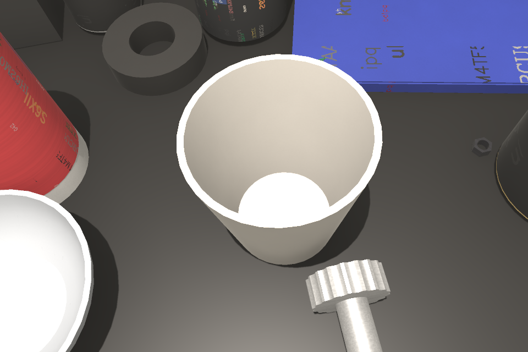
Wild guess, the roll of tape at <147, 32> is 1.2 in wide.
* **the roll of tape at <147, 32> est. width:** 2.6 in
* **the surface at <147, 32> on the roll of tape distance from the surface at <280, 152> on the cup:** 5.7 in
